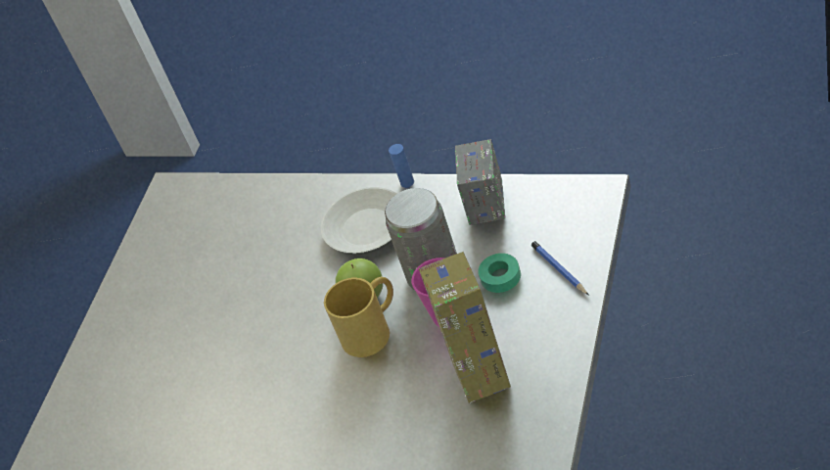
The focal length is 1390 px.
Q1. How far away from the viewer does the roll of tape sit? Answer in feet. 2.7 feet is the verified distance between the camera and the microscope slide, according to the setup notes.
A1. 6.9 feet

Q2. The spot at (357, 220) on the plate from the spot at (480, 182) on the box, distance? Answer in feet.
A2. 0.8 feet

